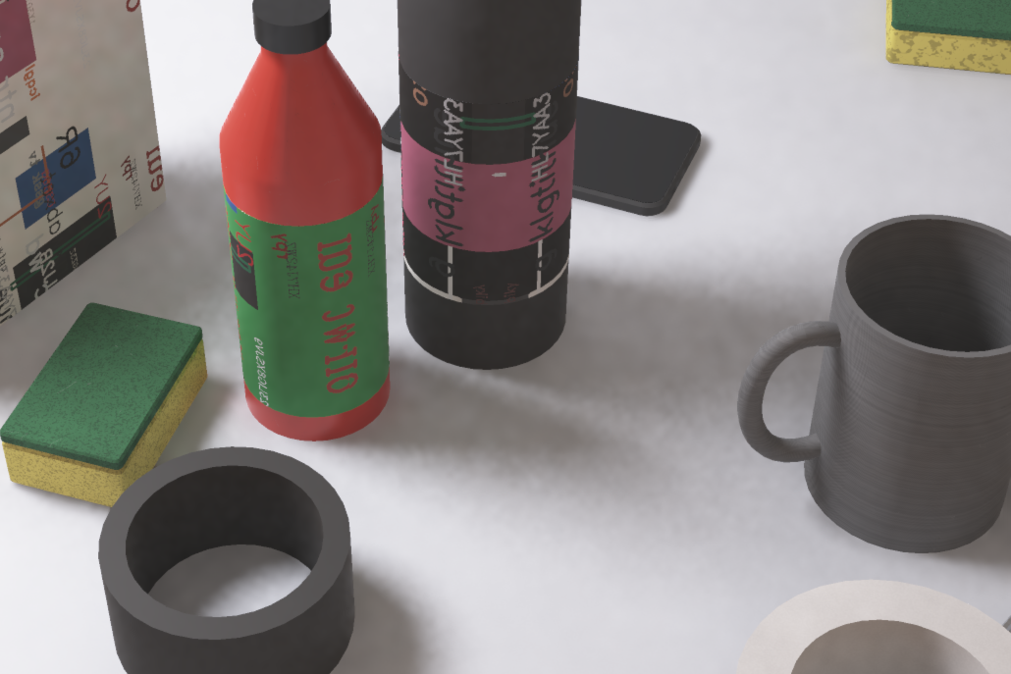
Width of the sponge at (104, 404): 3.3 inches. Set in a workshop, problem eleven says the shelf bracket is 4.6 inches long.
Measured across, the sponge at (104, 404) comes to 3.3 inches.
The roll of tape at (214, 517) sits 40.1 inches from the camera.
